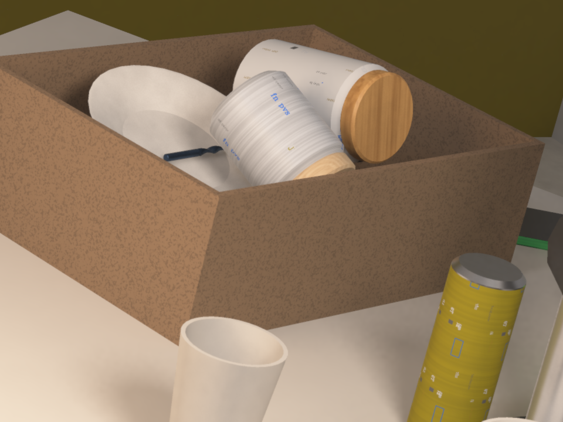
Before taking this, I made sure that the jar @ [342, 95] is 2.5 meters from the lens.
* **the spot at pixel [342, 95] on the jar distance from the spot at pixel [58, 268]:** 0.3 meters
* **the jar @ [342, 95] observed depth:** 2.5 meters
